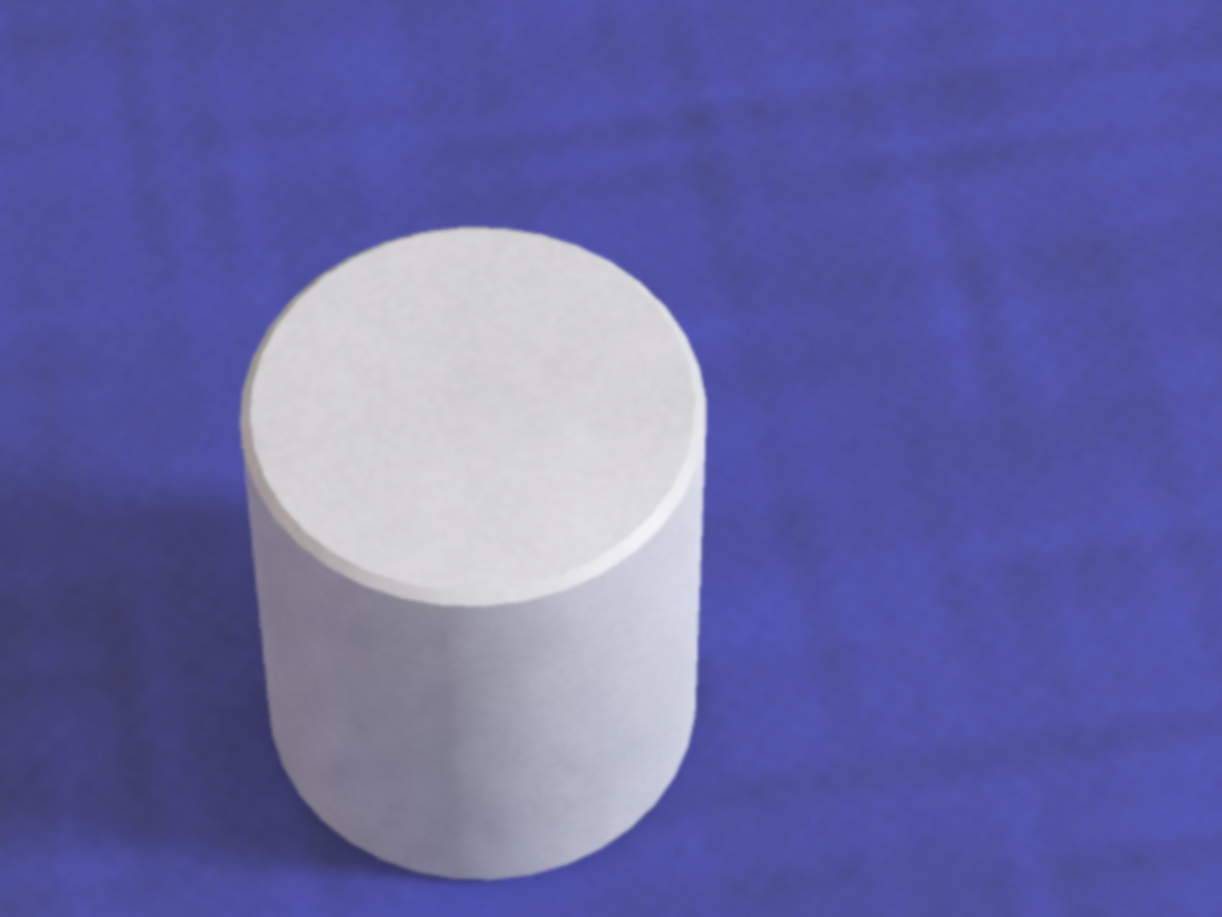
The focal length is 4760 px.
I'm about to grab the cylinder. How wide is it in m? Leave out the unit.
0.033
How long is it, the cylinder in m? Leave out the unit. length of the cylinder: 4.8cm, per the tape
0.048
